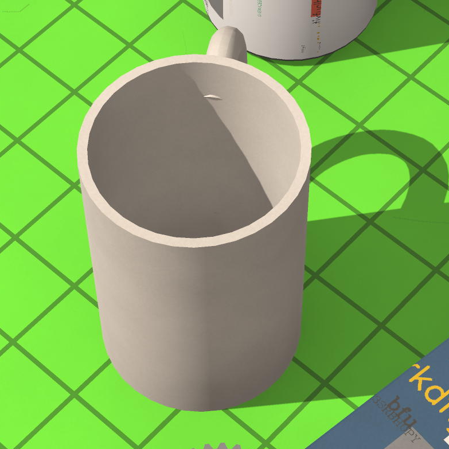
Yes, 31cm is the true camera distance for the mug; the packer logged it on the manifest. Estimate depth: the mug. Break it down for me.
Distance ≈ 31.0 cm (as stated)
So the depth is 31.0 cm.
